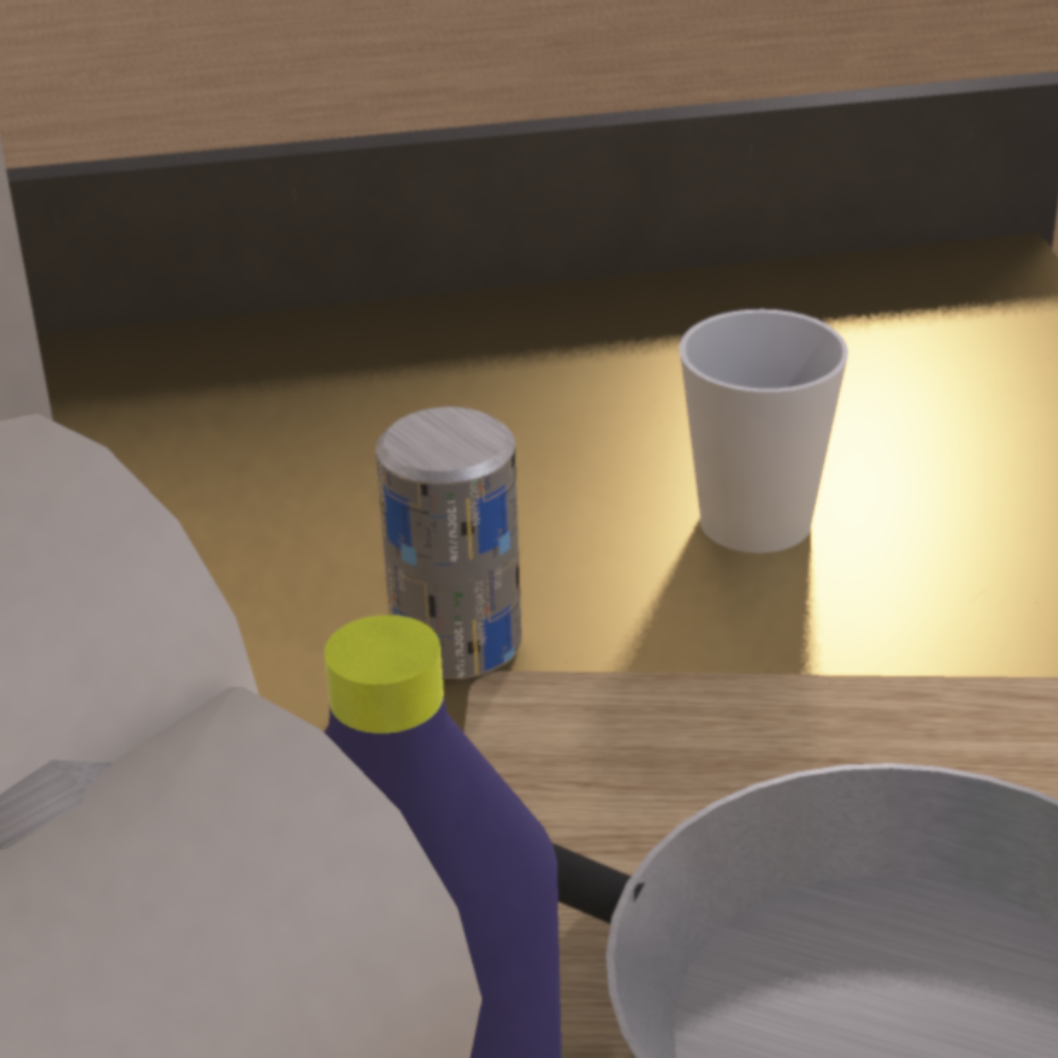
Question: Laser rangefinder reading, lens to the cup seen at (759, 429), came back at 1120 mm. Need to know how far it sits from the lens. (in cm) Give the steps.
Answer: Depth ~ 112.0 cm, as given
No estimate is needed, so the answer is 112.0 cm.
